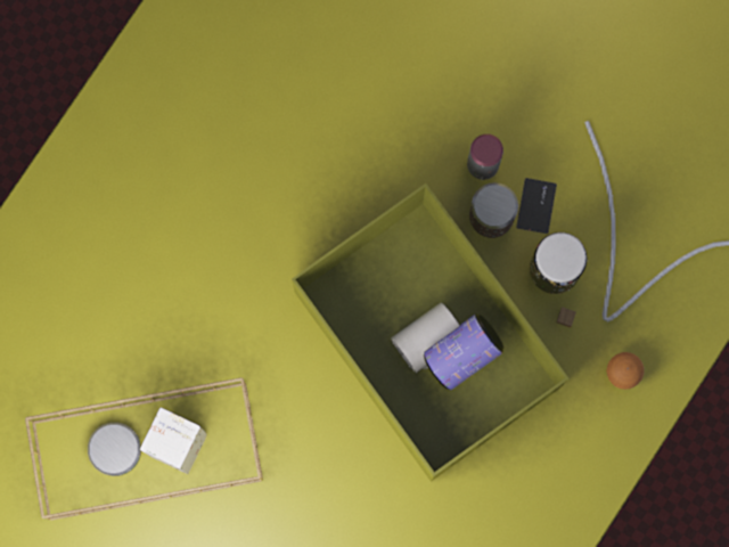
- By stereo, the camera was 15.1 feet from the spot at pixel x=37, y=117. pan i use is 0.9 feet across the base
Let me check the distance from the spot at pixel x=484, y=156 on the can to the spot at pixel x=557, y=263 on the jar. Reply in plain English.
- Straight-line distance, the spot at pixel x=484, y=156 on the can to the spot at pixel x=557, y=263 on the jar: 0.6 feet.
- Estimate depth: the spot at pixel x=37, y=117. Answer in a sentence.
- The spot at pixel x=37, y=117 has a depth from the camera of 15.1 feet.
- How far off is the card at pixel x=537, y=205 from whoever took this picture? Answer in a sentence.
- The distance from the camera to the card at pixel x=537, y=205 is 12.5 feet.
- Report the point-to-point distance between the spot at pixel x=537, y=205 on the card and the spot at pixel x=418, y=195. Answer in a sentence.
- Taking depth into account, the spot at pixel x=537, y=205 on the card and the spot at pixel x=418, y=195 are 0.7 feet apart.
